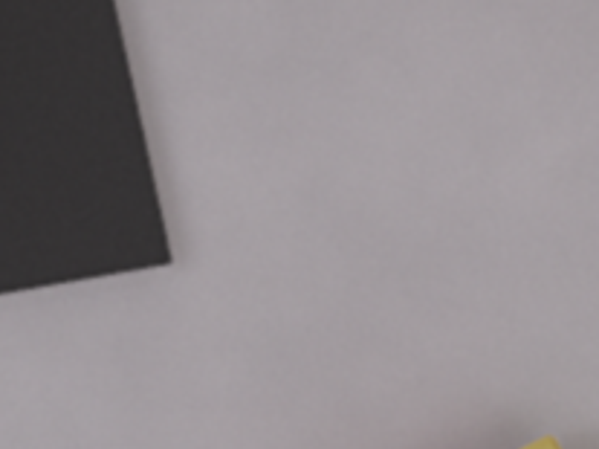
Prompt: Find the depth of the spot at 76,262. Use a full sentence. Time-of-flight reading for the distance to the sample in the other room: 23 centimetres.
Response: The distance between the lens and the spot at 76,262 is 23 centimetres.

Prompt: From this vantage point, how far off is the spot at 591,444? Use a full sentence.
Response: The camera sees the spot at 591,444 at a depth of 23 centimetres.

